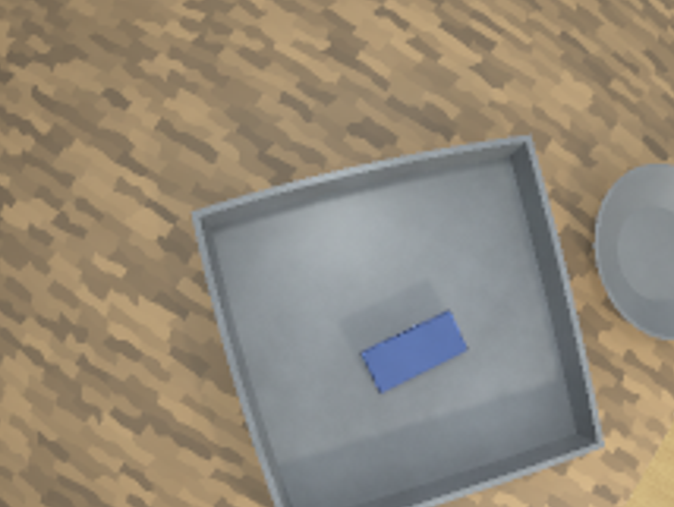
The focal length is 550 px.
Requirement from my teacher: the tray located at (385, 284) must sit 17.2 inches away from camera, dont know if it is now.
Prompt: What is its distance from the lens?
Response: 15.1 inches

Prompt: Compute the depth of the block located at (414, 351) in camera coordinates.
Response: 14.2 inches

